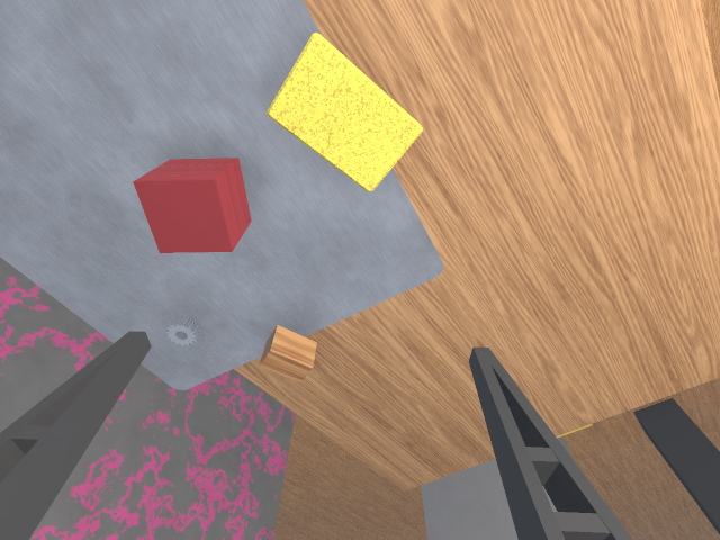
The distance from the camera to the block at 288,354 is 391 mm.
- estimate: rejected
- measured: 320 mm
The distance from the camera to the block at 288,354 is 320 mm.
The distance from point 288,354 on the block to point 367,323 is 79 mm.
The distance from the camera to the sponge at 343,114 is 219 mm.
